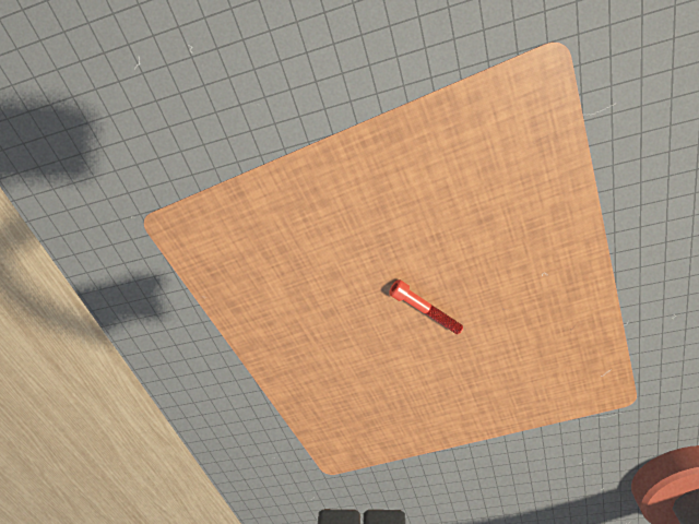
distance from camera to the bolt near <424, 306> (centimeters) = 30.2
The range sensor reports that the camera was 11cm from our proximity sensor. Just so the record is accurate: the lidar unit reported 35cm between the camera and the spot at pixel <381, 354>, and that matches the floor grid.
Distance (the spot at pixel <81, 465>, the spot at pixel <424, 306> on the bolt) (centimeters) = 208.1
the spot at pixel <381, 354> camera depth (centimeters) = 35
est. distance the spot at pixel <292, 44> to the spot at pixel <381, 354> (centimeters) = 21.8
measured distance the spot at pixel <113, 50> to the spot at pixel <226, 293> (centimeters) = 16.1
